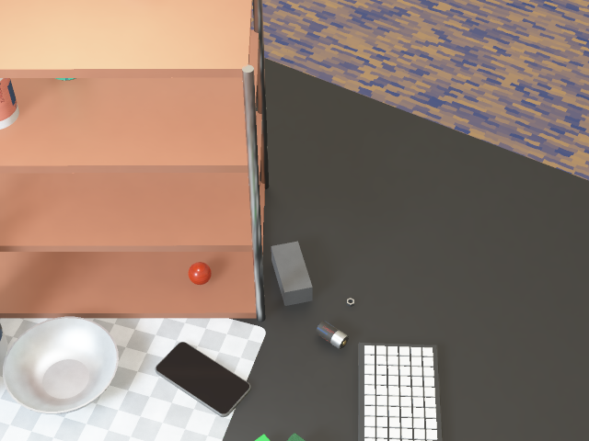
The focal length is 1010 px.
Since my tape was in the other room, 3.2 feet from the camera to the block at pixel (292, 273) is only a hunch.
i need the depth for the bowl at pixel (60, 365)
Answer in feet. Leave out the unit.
5.4
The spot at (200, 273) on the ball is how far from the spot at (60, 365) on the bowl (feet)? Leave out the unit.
0.9
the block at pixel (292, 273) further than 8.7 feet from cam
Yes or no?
no
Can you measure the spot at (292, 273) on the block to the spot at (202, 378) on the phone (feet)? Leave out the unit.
0.8
